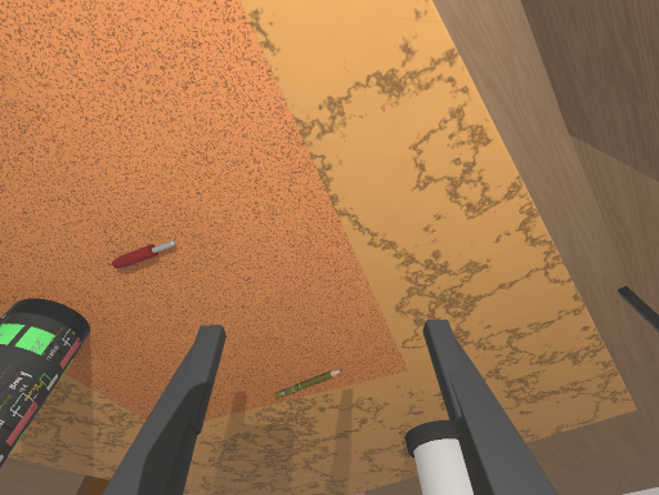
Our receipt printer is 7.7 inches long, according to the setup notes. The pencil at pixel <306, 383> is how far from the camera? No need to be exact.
14 inches
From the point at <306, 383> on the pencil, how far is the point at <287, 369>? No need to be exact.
1 inch
